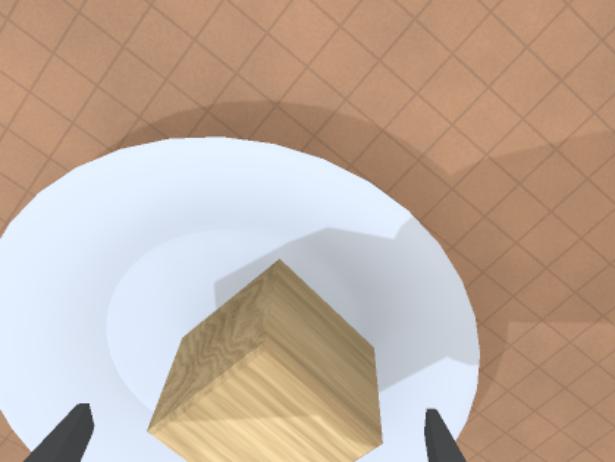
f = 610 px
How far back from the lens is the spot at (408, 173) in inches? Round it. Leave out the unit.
7
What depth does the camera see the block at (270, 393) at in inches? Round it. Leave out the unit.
6
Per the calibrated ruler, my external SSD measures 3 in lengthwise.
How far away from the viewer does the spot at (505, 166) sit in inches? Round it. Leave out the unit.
7
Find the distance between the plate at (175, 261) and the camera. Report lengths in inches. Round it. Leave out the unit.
7
